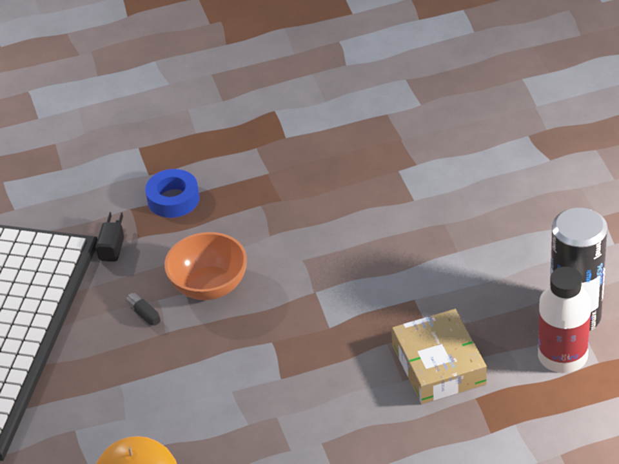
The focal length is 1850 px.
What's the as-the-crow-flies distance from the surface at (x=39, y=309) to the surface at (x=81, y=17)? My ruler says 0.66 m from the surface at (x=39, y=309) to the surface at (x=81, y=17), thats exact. The direct distance between the surface at (x=39, y=309) and the surface at (x=81, y=17) works out to 0.66 m.
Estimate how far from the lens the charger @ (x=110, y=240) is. The z-distance from the camera to the charger @ (x=110, y=240) is 2.57 m.
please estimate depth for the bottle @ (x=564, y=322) Measured from the camera, the bottle @ (x=564, y=322) is 2.33 m away.
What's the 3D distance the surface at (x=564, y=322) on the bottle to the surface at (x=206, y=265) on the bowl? Straight-line distance, the surface at (x=564, y=322) on the bottle to the surface at (x=206, y=265) on the bowl: 0.53 m.
